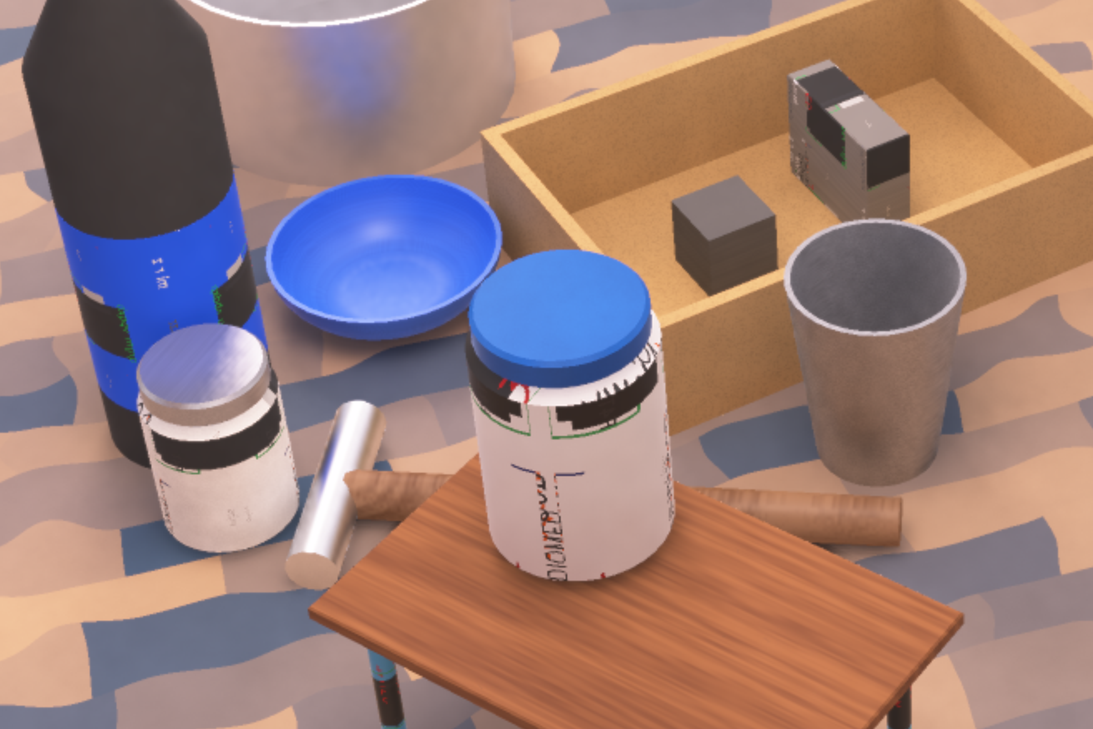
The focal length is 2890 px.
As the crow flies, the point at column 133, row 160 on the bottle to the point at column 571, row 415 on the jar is 31.5 cm.
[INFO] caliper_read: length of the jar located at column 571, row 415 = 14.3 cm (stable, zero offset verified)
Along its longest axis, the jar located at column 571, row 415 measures 14.3 cm.
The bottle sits 137.2 cm from the camera.
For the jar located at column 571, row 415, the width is 7.9 cm.
